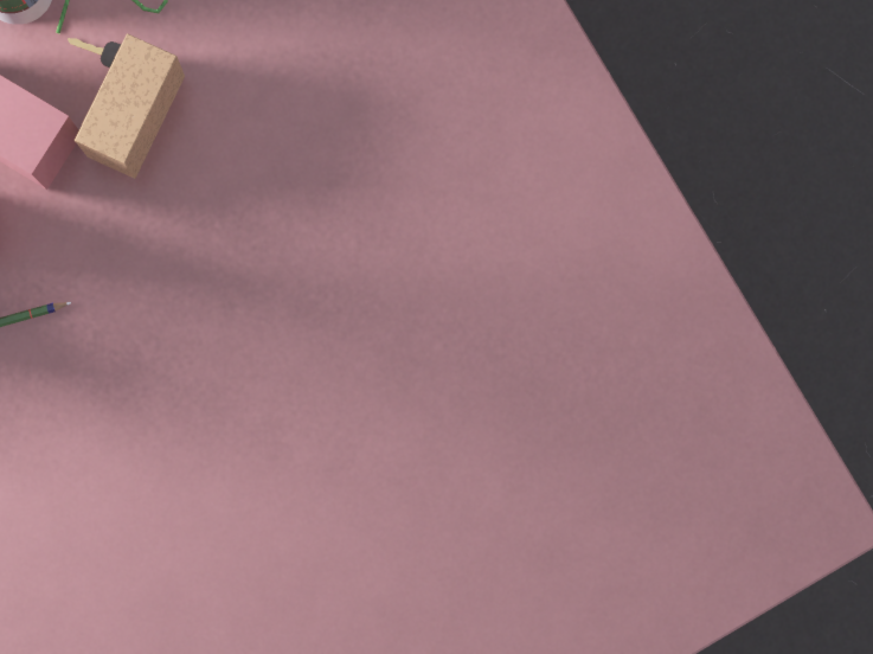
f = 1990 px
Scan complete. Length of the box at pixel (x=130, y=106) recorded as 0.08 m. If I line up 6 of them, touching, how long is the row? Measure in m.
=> 0.48 m.
